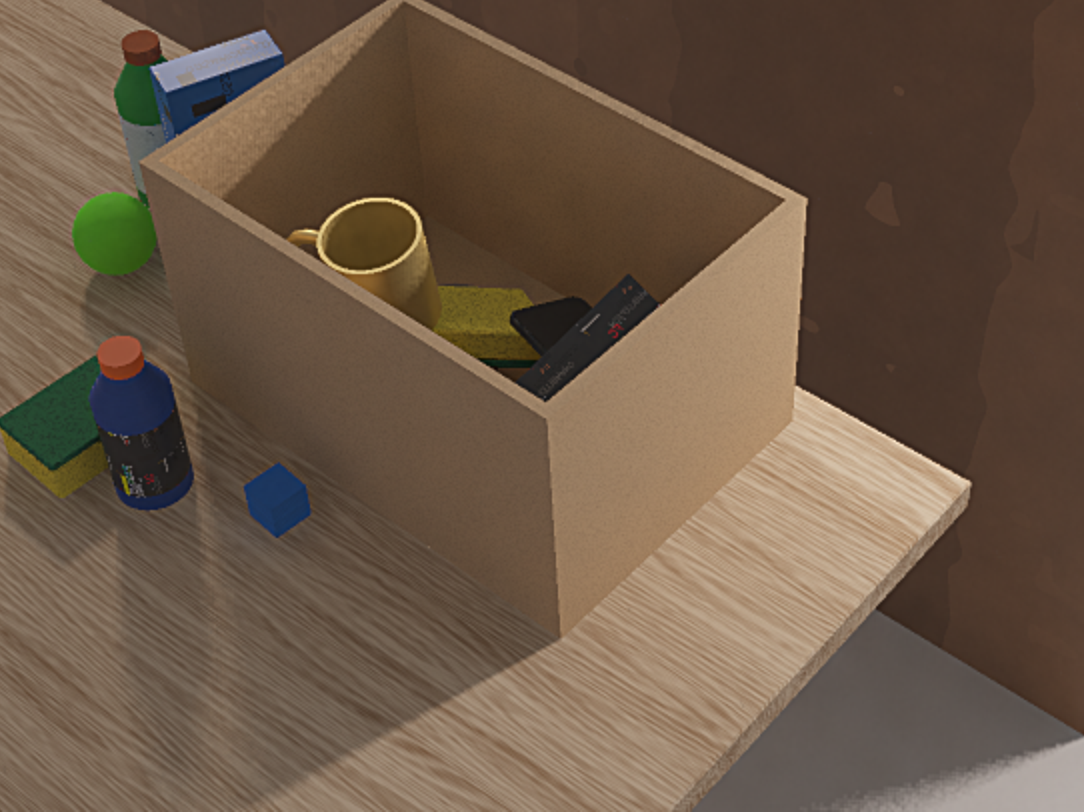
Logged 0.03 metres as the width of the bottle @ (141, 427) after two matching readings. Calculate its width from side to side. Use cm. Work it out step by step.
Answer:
True size ≈ 3.0 cm, as given
There's nothing to calculate: the width is 3.0 cm.
